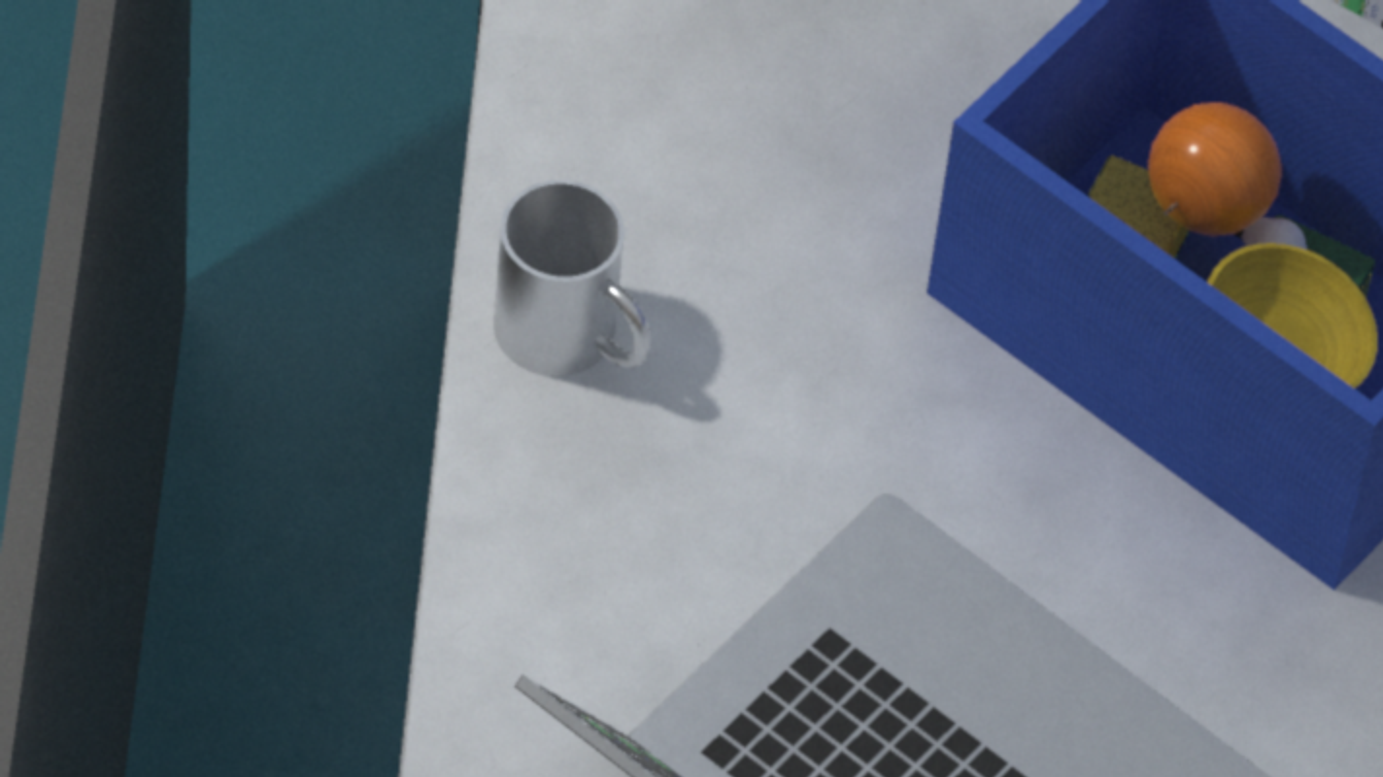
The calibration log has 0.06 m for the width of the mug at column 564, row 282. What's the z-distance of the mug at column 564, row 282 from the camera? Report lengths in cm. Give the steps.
Actual span ~ 6.0 cm (as stated)
Endpoints: (496, 285), (620, 270)
Span in the image = sqrt((620 - 496)**2 + (285 - 270)**2) = 125 px
Focal length ~ 8020 px
Distance = focal length * actual span / span in the image = 8020 * 6.0 / 125 = 385.0 cm
